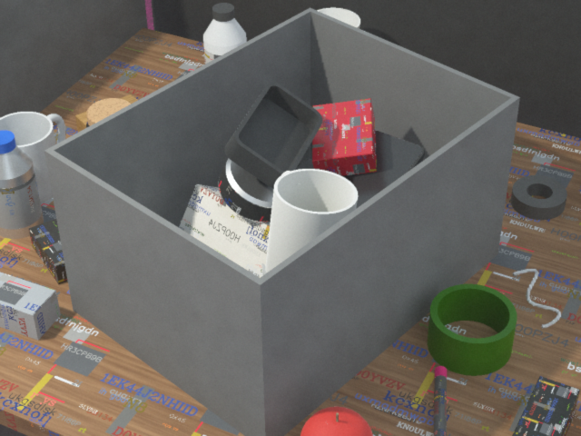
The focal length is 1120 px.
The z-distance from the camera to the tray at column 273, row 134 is 1.22 m.
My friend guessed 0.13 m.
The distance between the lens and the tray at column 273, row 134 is 1.22 m.
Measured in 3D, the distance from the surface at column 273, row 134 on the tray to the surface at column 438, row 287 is 0.25 m.
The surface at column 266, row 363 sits 1.03 m from the camera.
